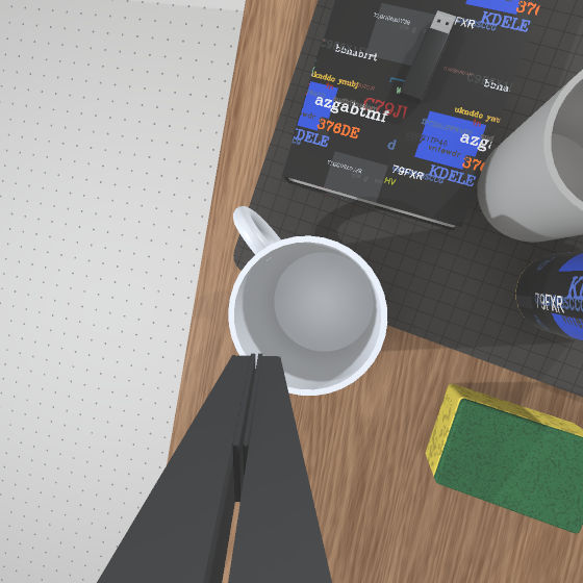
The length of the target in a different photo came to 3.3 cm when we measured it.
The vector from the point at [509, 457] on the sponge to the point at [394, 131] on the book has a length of 21.6 cm.
